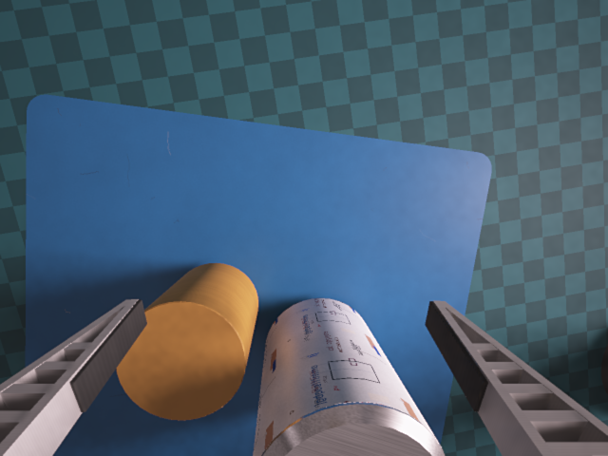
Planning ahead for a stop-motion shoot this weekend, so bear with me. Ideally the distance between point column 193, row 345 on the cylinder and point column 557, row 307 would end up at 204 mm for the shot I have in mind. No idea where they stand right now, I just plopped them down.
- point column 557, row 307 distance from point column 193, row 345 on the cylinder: 253 mm.
